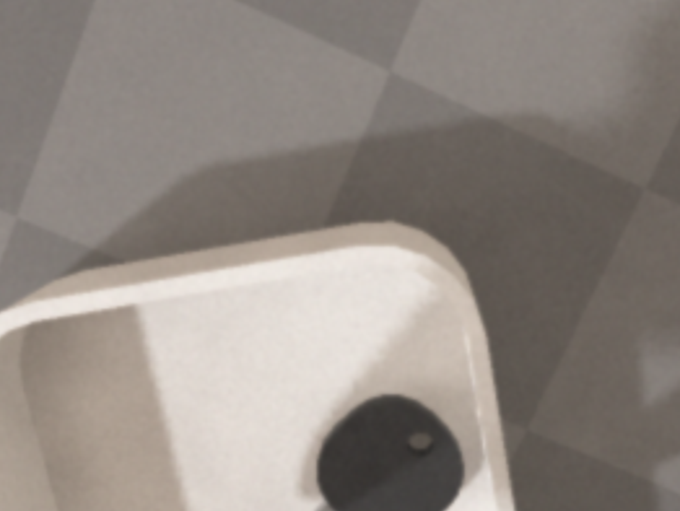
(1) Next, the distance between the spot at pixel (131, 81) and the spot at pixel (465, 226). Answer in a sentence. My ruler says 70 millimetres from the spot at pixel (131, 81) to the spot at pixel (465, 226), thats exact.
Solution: A straight line from the spot at pixel (131, 81) to the spot at pixel (465, 226) would be 70 millimetres long.
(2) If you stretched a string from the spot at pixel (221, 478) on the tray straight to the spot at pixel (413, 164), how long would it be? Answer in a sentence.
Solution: The straight-line distance between the spot at pixel (221, 478) on the tray and the spot at pixel (413, 164) is 75 millimetres.
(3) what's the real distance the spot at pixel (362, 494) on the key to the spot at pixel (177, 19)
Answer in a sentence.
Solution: The distance from the spot at pixel (362, 494) on the key to the spot at pixel (177, 19) is 99 millimetres.
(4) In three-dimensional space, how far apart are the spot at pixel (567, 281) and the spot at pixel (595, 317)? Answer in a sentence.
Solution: The segment joining the spot at pixel (567, 281) and the spot at pixel (595, 317) has a length of 10 millimetres.
